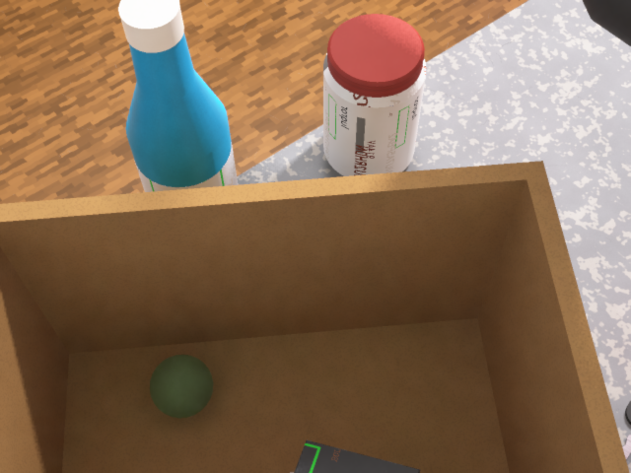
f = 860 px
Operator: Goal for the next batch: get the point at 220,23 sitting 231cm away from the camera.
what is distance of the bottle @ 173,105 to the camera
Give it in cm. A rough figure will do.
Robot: 47cm.
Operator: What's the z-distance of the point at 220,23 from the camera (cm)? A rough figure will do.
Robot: 191cm.
